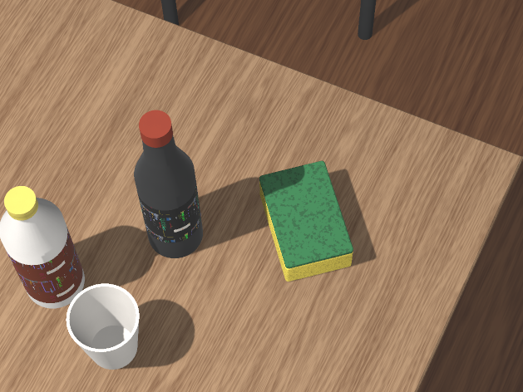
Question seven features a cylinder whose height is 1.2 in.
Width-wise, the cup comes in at 3 in.
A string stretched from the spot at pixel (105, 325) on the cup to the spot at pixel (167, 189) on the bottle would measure 7 in.
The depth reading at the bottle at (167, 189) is 46 in.
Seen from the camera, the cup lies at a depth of 50 in.
